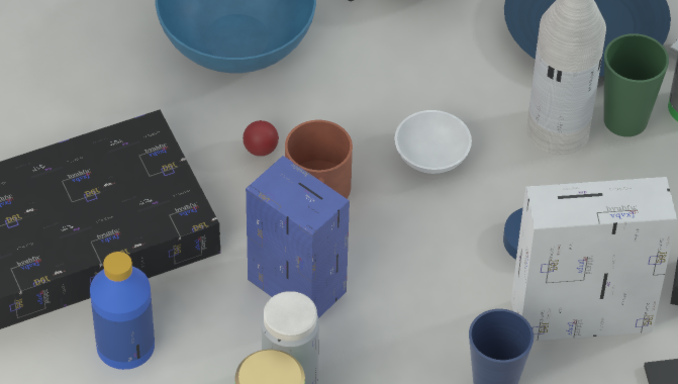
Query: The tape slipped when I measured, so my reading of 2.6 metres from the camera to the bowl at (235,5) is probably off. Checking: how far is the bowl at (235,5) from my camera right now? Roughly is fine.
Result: 2.9 metres
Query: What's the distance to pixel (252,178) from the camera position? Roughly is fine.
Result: 2.7 metres
